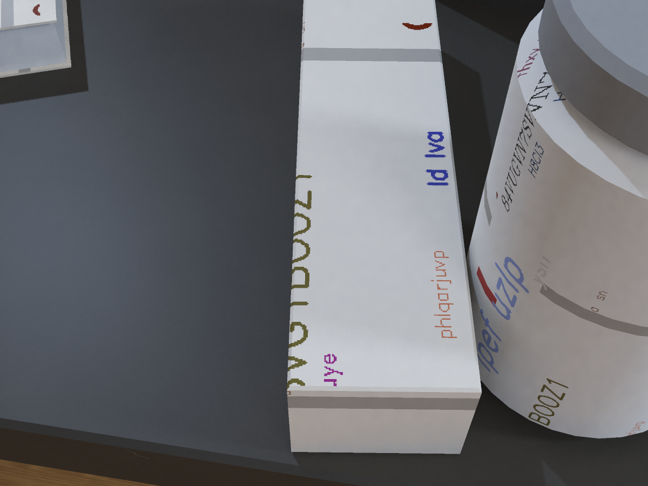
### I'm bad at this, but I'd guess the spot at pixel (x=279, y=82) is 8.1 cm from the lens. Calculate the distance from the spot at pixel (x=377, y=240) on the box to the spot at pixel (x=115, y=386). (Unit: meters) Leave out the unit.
0.085

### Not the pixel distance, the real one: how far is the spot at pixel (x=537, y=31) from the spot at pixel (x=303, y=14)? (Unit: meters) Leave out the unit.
0.121

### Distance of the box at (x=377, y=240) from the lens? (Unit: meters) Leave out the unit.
0.21

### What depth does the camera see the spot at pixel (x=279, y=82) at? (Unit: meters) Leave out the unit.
0.302

